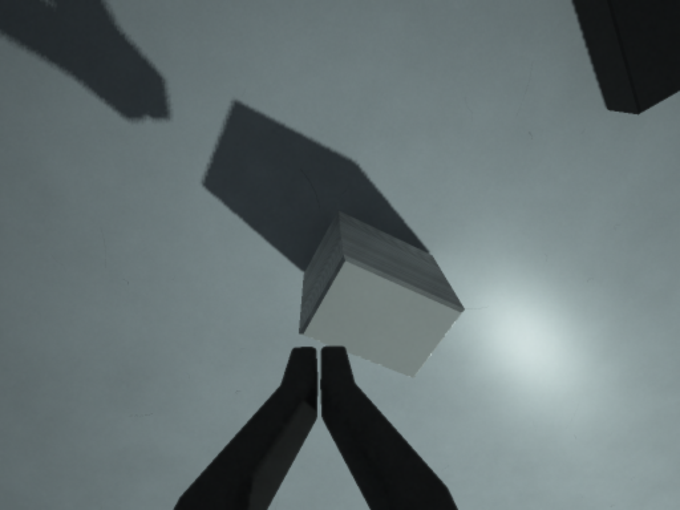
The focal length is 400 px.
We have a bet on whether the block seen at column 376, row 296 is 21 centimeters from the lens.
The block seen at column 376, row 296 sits 15 centimeters from the camera.
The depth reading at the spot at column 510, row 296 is 22 centimeters.
